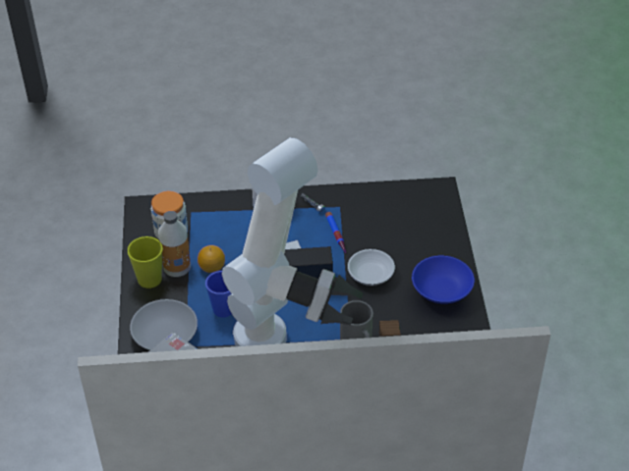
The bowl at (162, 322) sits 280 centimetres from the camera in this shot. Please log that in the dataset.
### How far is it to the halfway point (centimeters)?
140 centimetres

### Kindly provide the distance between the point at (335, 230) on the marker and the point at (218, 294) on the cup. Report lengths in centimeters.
approximately 39 centimetres

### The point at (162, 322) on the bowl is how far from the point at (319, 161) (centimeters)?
approximately 144 centimetres

